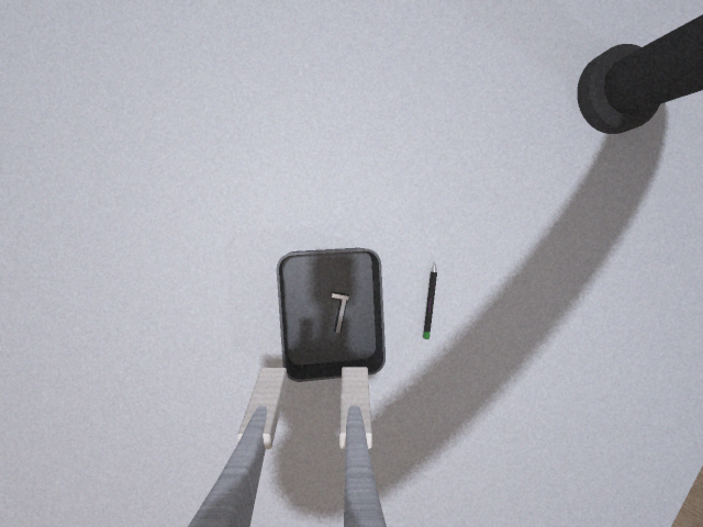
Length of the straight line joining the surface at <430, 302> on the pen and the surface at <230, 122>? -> 27.6 cm
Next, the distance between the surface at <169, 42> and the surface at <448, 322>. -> 40 cm
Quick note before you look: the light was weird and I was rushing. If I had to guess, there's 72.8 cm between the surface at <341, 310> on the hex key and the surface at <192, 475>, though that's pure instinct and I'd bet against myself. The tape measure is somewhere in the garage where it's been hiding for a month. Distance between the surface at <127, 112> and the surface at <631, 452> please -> 68.1 cm
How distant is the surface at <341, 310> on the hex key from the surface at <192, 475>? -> 23.3 cm
